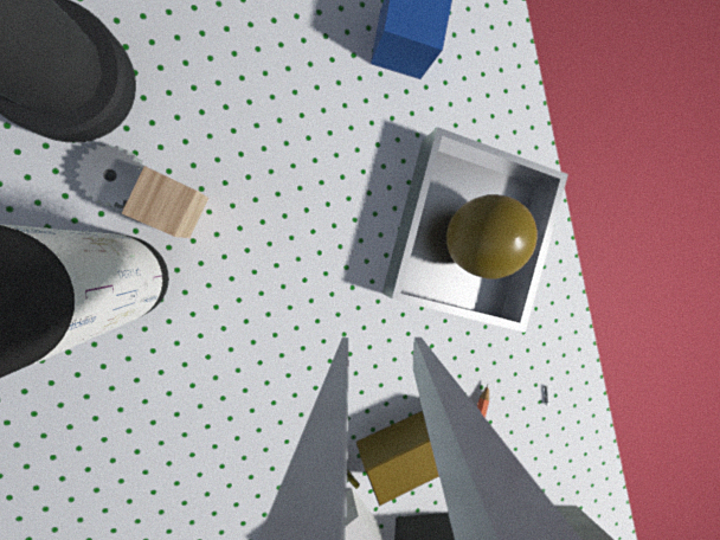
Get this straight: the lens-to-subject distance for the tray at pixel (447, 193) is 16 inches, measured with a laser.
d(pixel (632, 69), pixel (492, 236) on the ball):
80.4 inches
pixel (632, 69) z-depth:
66.4 inches
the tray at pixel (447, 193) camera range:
16 inches
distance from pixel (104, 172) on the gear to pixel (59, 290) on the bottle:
7.3 inches
